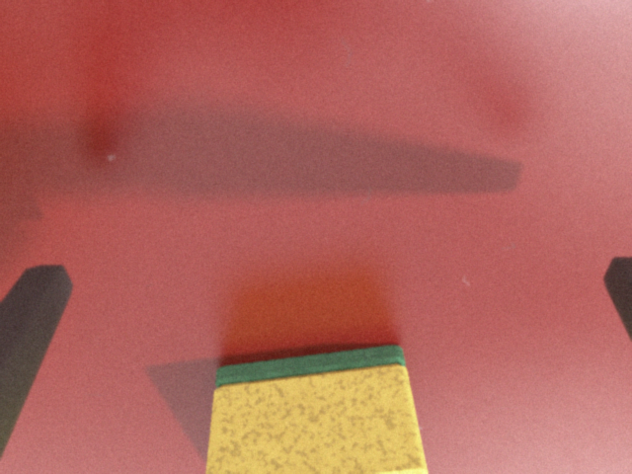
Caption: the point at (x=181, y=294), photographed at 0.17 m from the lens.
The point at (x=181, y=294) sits 0.17 m from the camera.
